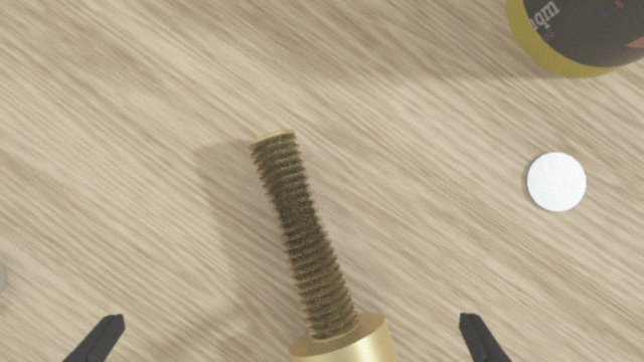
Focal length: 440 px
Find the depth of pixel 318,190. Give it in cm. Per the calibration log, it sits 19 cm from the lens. 19 cm
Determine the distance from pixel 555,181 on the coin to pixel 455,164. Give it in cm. about 4.4 cm
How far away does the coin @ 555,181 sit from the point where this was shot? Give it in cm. about 19.1 cm
